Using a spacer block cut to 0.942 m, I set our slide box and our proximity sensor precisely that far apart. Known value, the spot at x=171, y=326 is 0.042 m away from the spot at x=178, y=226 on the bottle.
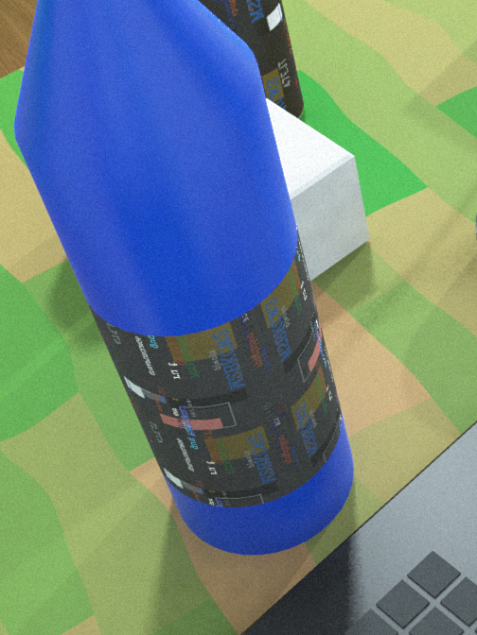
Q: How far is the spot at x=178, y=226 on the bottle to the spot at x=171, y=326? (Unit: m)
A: 0.042 m
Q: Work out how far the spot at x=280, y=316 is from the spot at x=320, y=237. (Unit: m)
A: 0.167 m
